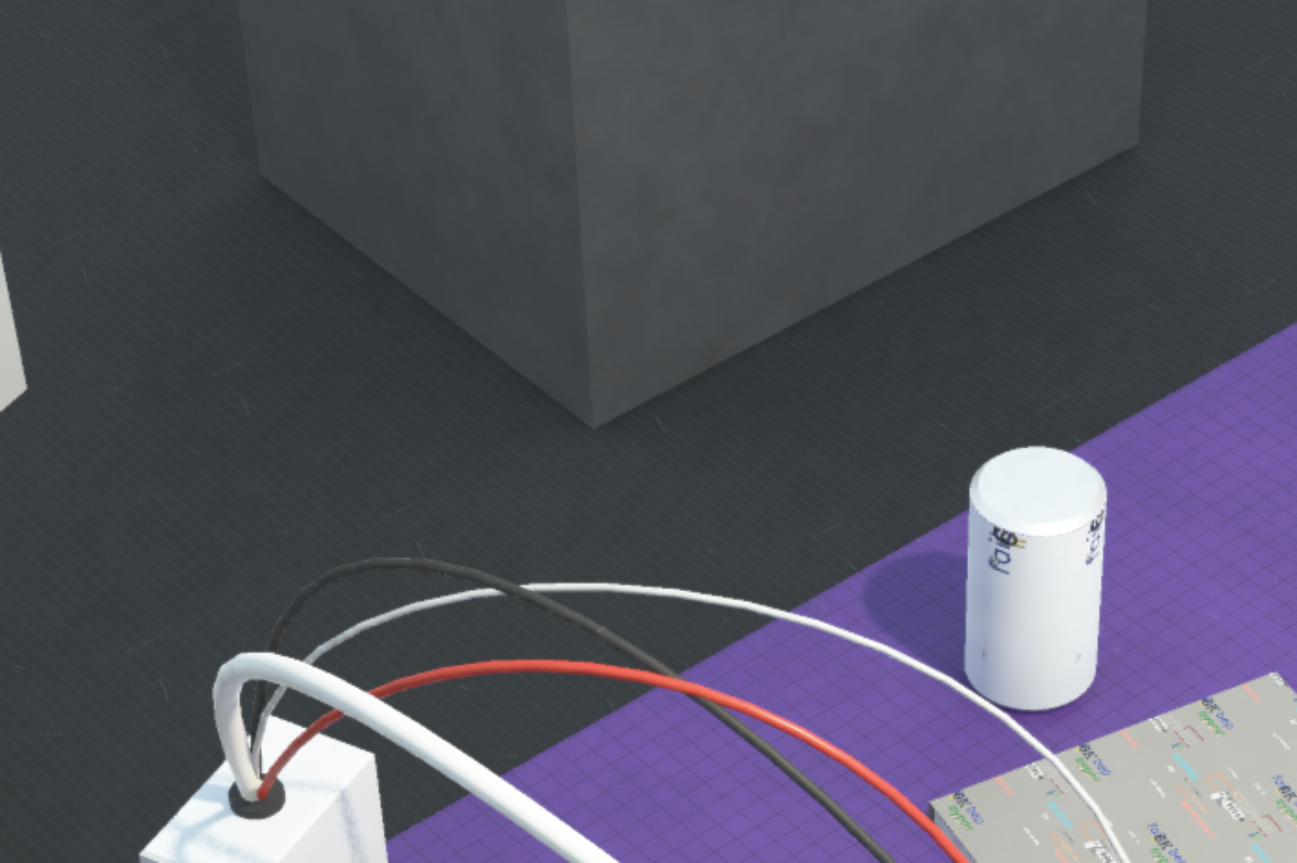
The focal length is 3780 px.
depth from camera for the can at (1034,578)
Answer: 1.82 meters
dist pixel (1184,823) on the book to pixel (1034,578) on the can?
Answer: 0.14 meters
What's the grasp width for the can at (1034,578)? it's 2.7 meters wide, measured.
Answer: 2.7 meters can't be right. It looks like about 0.06 meters.
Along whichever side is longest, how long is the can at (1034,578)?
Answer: 0.13 meters
